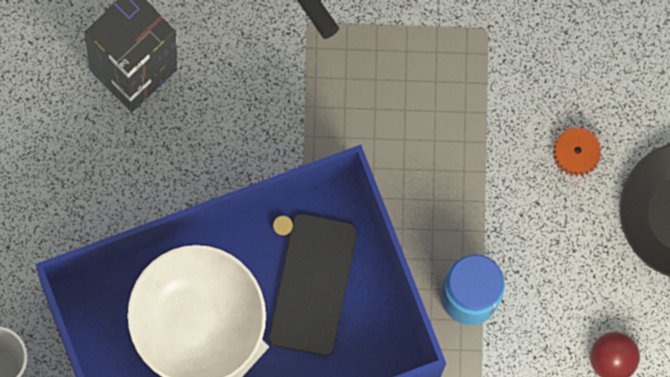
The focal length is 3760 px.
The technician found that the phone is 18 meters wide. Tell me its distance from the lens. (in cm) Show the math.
18 meters can't be right, so I'll go by the picture.
Actual size ≈ 7.5 cm
Edges: (280, 278), (345, 291)
Apparent size = √((345 - 280)² + (291 - 278)²) = 66 px
Depth = focal length × actual size / apparent size = 3760 × 7.5 / 66 = 427.3 cm
